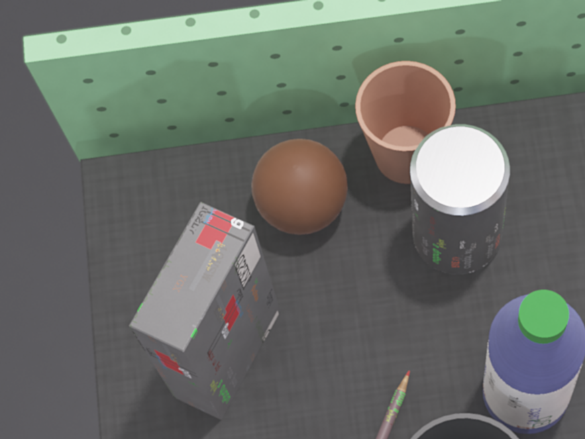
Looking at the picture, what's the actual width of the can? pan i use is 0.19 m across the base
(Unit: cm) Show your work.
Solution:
Distance ≈ 96.3 cm
Endpoints: (411, 199), (506, 199)
Size in pixels = 506 - 411 = 95 px
Focal length ≈ 1440 px
Actual size = distance × size in pixels / focal length = 96.3 × 95 / 1440 = 6.4 cm
